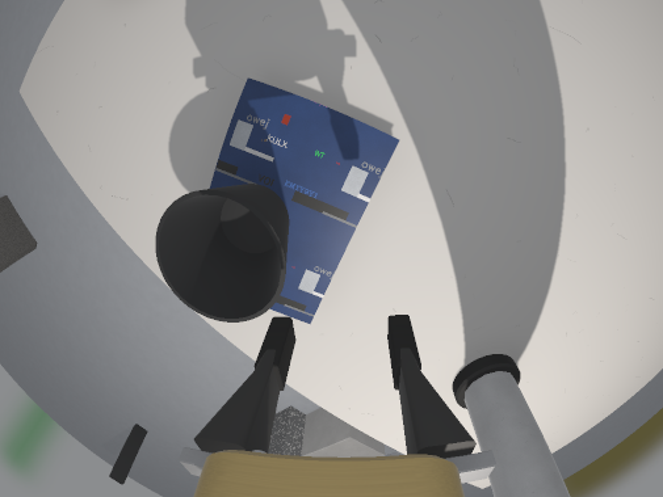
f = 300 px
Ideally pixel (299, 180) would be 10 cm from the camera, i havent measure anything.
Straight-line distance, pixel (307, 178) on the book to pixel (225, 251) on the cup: 9 cm.
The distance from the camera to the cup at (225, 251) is 24 cm.
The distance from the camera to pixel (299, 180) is 23 cm.
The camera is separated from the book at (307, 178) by 23 cm.
